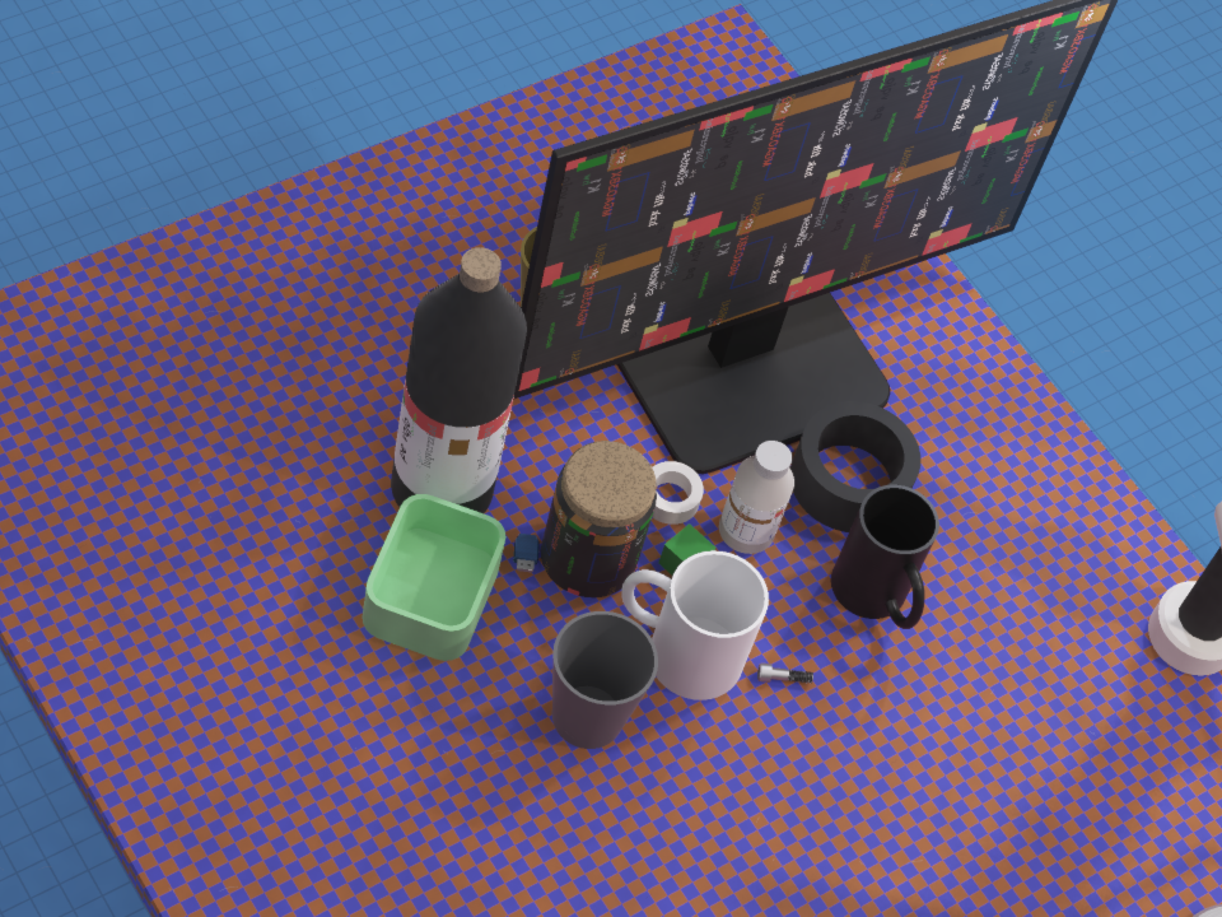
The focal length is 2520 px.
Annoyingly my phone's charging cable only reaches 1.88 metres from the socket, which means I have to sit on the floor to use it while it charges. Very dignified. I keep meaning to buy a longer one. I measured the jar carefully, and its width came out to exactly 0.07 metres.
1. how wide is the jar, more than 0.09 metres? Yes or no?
No
